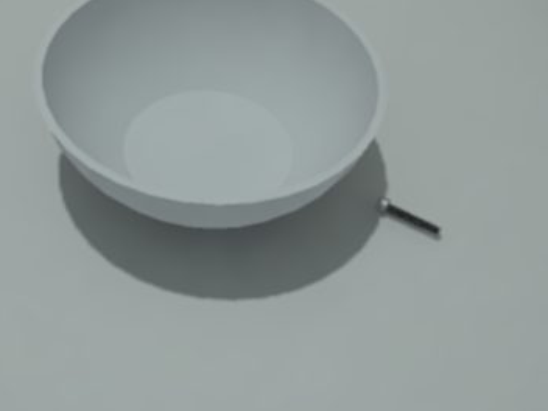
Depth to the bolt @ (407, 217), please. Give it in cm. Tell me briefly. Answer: Maybe 30.3 centimetres.
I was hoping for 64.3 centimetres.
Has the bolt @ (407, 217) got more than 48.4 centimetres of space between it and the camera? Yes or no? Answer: no
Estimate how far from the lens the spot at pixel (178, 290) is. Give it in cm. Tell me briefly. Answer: It's about 27.6 centimetres away.
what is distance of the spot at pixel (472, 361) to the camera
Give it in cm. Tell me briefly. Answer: 27 centimetres, roughly.
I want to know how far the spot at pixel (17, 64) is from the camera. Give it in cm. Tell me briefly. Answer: Roughly 34.1 centimetres.
